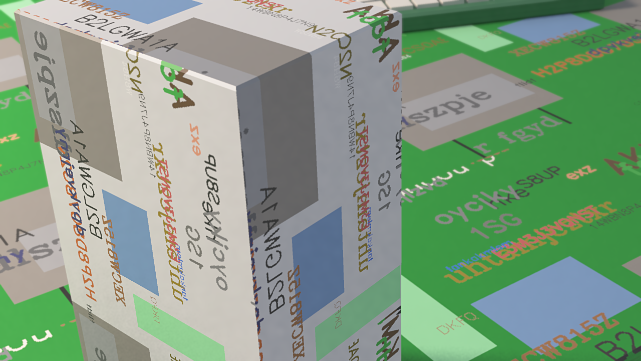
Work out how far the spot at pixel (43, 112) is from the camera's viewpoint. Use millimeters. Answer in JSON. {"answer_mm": 299}
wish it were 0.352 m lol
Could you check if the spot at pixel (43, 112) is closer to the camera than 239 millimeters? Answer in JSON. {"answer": false}
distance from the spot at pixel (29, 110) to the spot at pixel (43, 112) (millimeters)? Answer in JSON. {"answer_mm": 326}
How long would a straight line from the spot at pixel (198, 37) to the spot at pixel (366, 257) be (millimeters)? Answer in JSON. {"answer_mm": 85}
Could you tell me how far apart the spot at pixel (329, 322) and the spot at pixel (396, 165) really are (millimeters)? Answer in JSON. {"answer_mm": 51}
